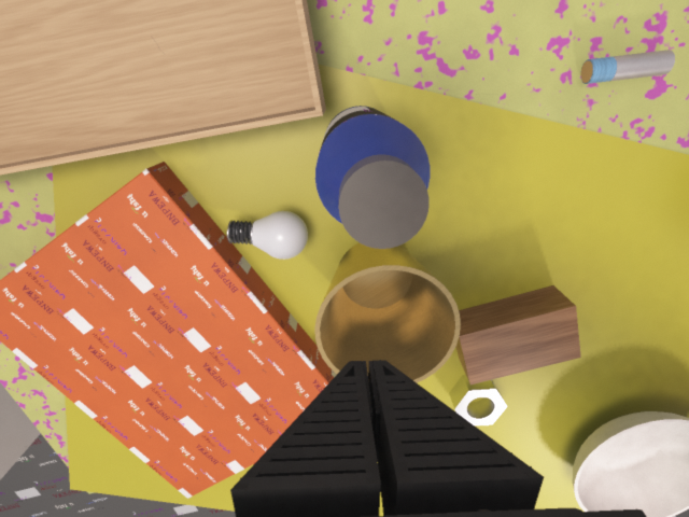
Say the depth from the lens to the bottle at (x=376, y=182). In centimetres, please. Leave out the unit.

13.1

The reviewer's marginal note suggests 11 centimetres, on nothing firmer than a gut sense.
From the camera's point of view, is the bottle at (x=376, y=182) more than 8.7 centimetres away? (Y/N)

Y

